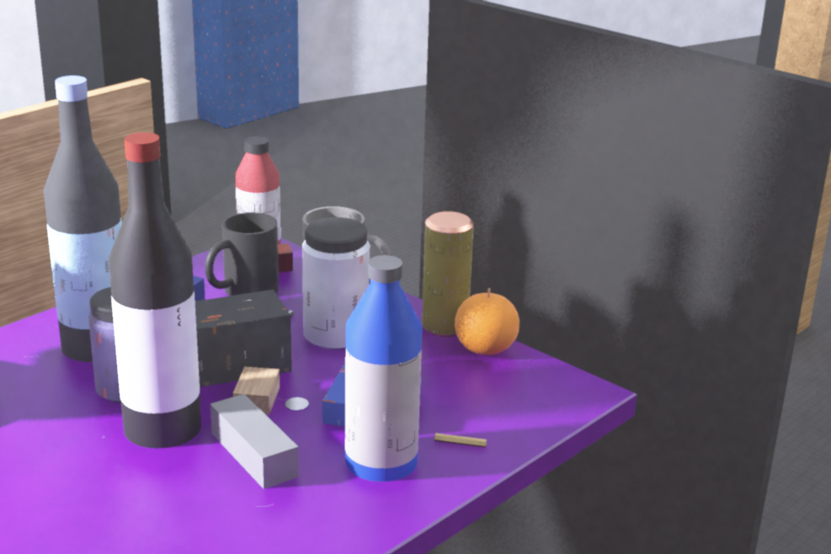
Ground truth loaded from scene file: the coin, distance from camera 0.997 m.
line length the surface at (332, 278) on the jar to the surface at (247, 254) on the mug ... 0.126 m
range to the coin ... 0.997 m
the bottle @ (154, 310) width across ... 0.057 m
